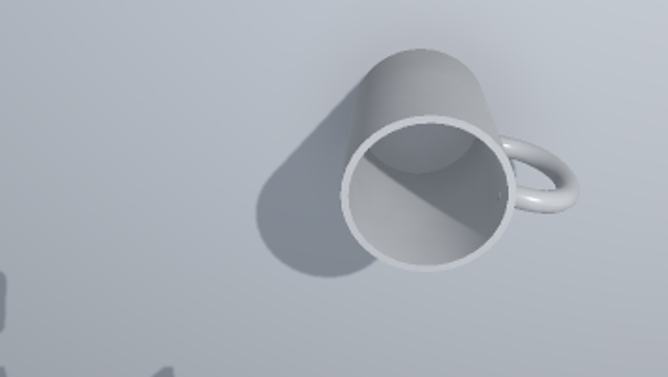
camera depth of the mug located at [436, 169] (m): 0.36
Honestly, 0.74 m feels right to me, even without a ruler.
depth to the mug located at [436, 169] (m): 0.36
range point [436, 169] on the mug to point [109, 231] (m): 0.19
